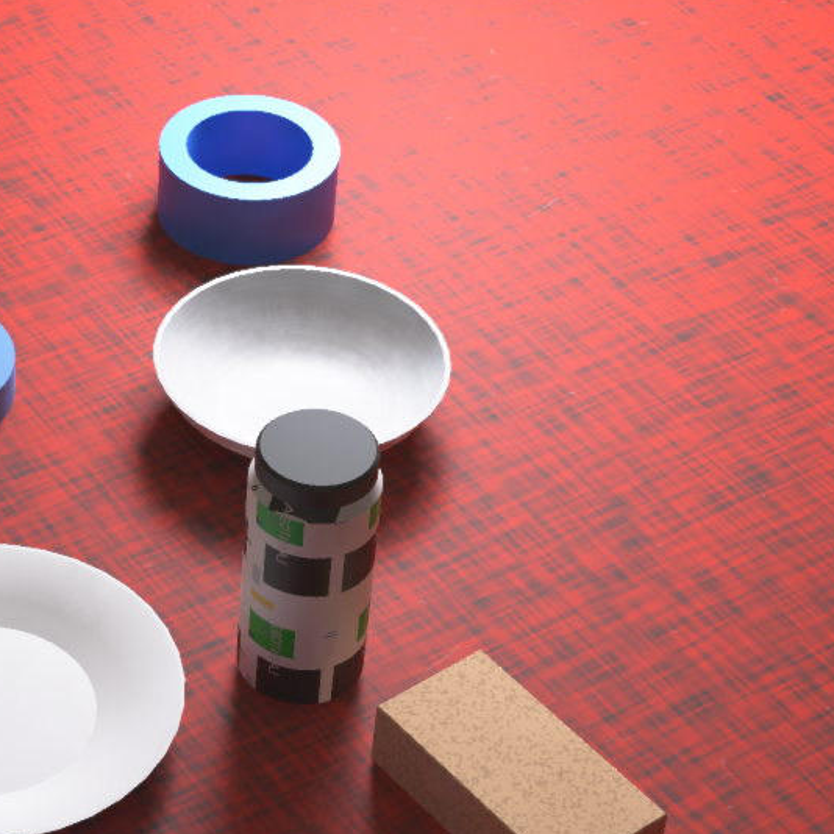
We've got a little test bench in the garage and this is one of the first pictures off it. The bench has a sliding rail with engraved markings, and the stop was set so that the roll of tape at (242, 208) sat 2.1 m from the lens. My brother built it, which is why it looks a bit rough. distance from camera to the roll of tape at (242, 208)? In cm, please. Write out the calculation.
Depth = 210.0 cm, as given
There's nothing to calculate: the depth is 210.0 cm.
